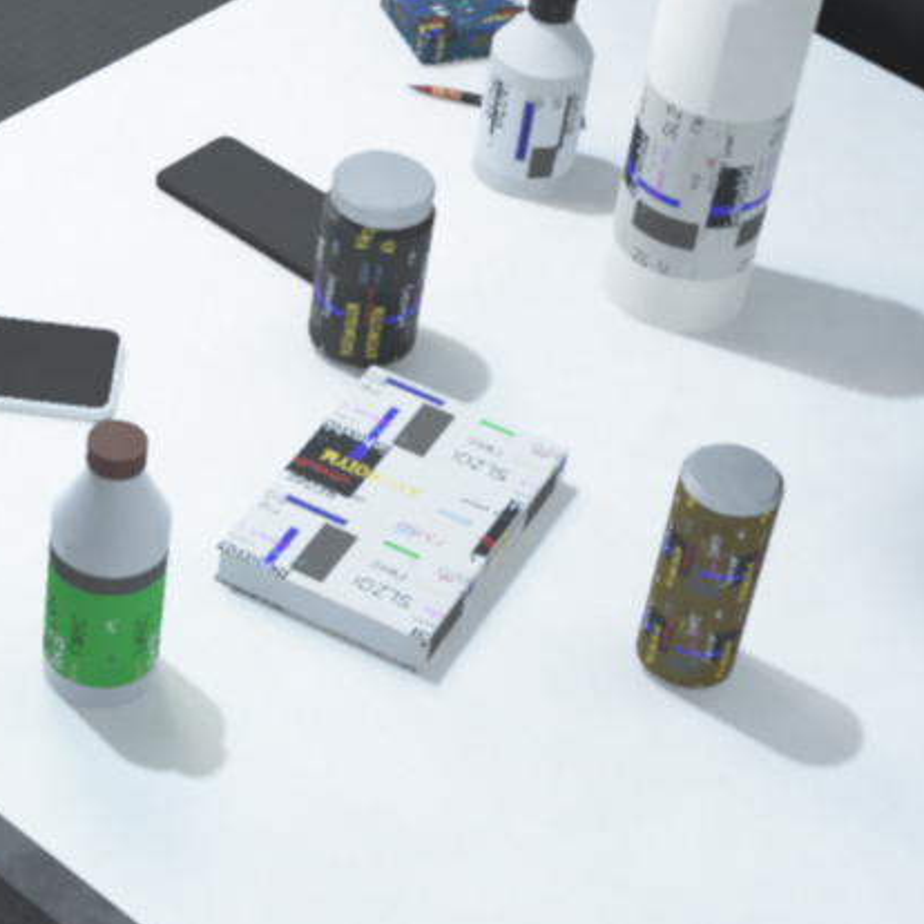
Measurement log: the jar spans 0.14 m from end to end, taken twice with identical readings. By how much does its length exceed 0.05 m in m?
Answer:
It works out to 0.09 m.
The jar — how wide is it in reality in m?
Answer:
0.07 m wide.
